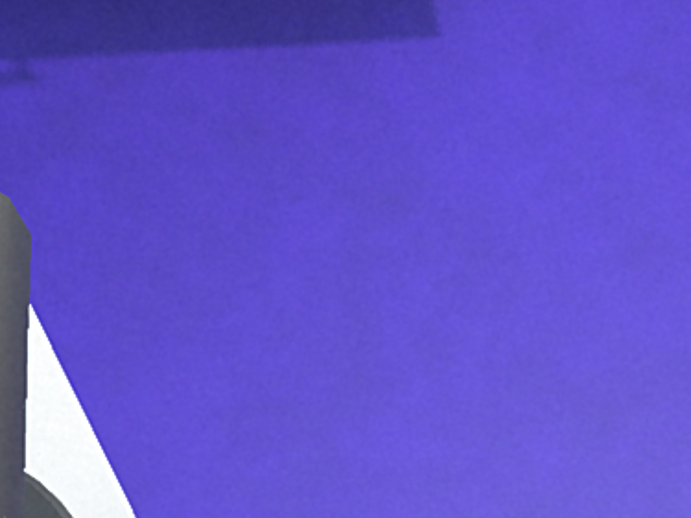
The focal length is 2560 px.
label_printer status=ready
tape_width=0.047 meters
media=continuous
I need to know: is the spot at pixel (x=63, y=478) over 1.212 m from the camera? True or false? false
